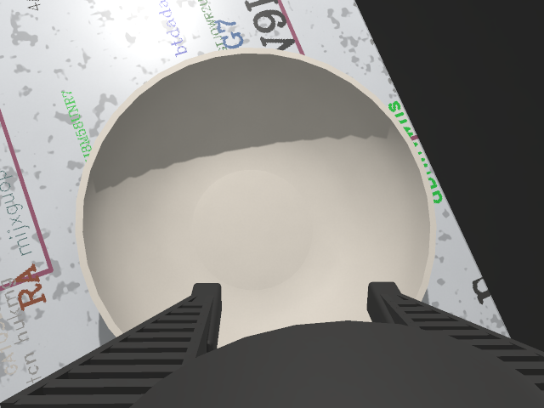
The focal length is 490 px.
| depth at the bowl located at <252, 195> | 25.9 cm |
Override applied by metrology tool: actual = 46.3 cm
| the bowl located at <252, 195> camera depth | 46.3 cm |
